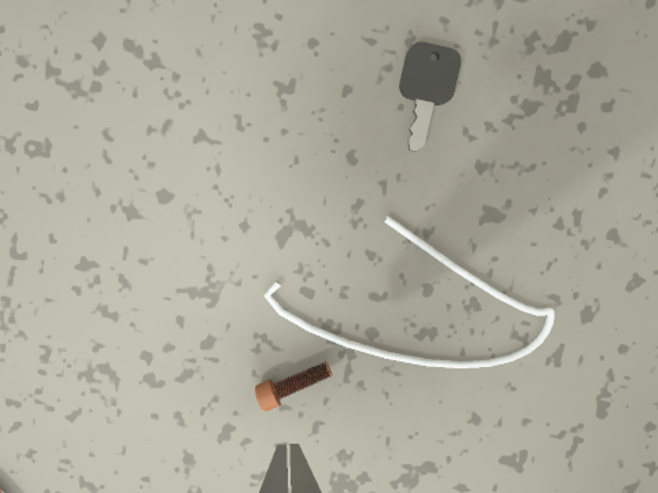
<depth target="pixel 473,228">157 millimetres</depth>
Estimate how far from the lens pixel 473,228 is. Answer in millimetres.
No need to estimate: it's 157 millimetres.
